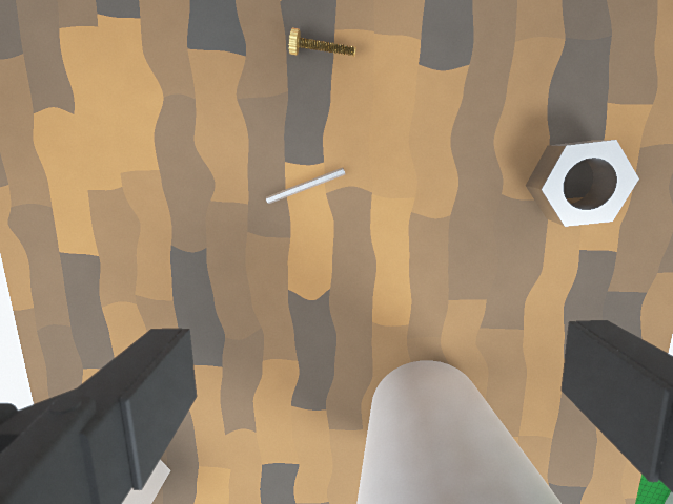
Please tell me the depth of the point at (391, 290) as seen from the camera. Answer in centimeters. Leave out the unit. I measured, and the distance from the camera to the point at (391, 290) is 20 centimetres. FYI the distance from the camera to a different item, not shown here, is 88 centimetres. 20
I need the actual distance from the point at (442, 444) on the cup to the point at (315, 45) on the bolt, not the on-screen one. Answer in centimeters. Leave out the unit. 16
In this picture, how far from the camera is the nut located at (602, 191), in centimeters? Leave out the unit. 17.4
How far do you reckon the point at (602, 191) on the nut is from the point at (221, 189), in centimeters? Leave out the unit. 16.8
